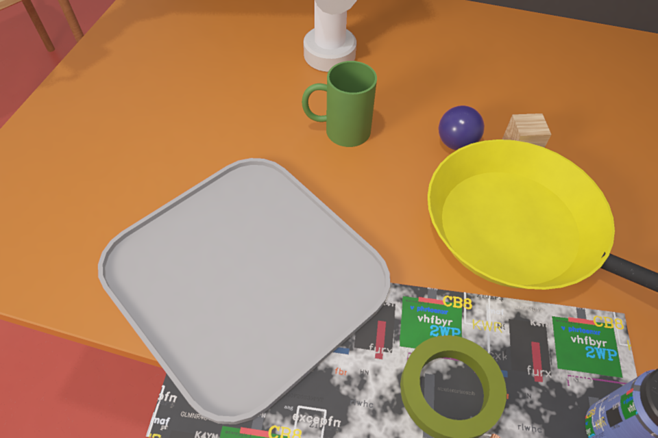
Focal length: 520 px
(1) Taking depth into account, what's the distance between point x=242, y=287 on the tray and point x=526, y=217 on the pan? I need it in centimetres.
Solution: 39.7 cm
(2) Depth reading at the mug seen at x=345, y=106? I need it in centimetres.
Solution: 72.5 cm
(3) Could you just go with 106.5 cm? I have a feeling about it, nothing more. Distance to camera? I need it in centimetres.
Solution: 72.5 cm
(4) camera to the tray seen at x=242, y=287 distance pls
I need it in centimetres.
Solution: 65 cm
